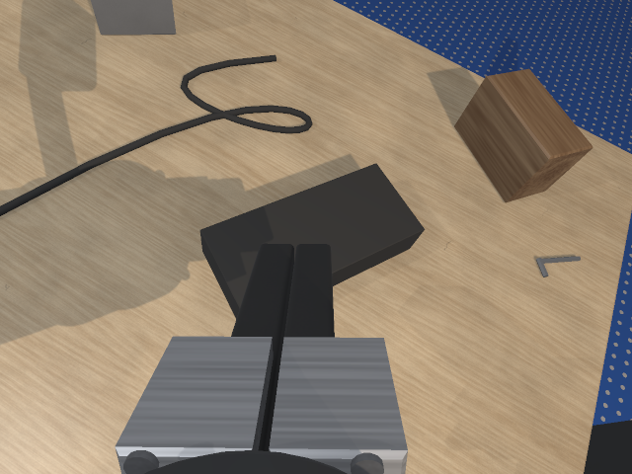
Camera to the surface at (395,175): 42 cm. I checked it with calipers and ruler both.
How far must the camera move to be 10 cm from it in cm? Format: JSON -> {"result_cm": 32}
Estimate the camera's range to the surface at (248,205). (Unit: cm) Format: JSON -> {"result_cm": 38}
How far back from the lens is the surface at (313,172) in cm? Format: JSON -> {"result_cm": 40}
